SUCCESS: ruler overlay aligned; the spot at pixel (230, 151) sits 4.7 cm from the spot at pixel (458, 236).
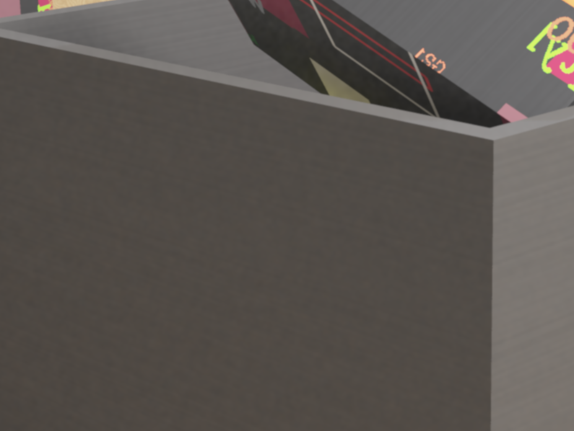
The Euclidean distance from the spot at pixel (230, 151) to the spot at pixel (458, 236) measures 4.7 cm.
